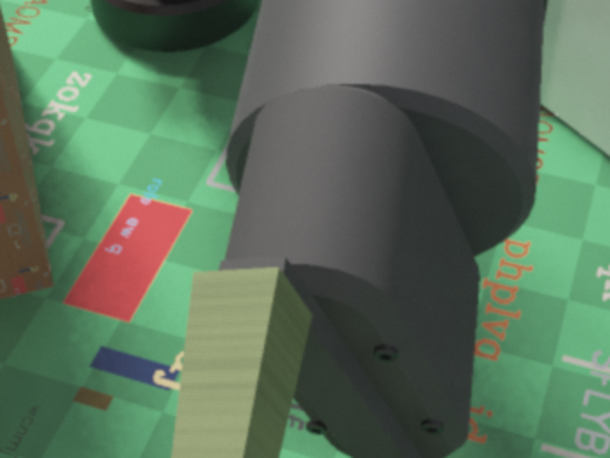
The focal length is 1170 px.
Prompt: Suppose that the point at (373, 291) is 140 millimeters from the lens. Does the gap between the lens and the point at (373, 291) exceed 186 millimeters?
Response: No

